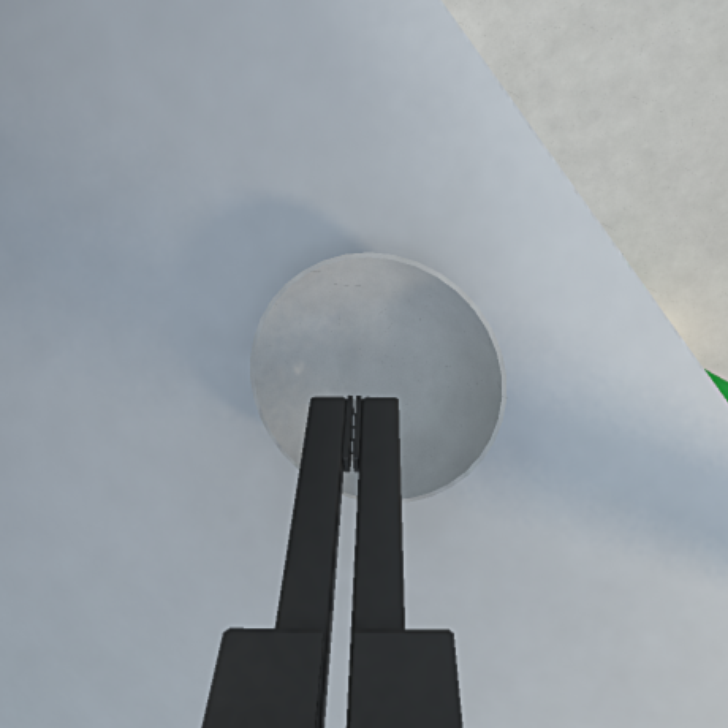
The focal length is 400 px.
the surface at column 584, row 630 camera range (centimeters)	33.6
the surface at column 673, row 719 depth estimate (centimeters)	33.8
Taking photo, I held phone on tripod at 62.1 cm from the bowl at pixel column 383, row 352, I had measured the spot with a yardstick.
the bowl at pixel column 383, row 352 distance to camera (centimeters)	62.1
